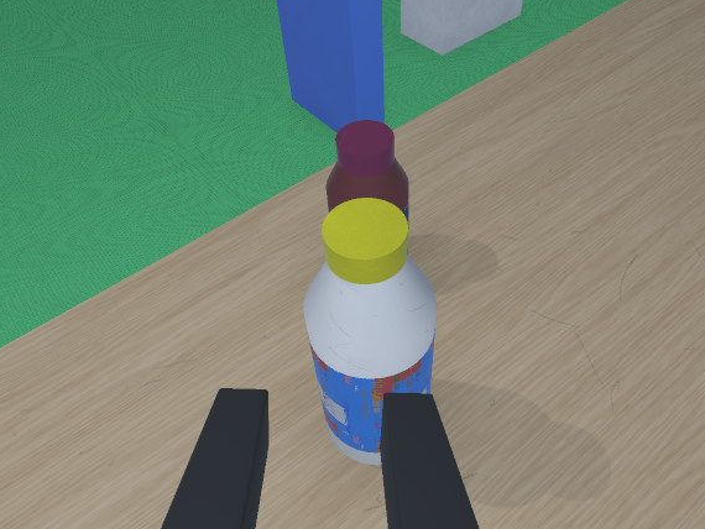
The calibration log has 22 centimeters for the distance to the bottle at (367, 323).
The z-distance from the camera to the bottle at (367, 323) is 22 centimeters.
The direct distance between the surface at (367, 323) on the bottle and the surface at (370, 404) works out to 5 centimeters.
